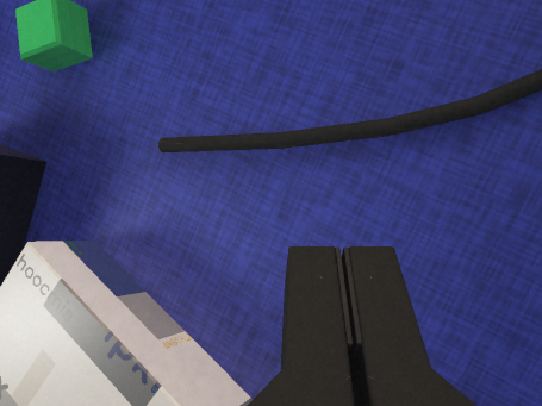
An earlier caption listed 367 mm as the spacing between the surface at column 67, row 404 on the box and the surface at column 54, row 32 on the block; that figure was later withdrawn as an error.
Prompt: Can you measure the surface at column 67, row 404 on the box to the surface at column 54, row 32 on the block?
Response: 148 mm

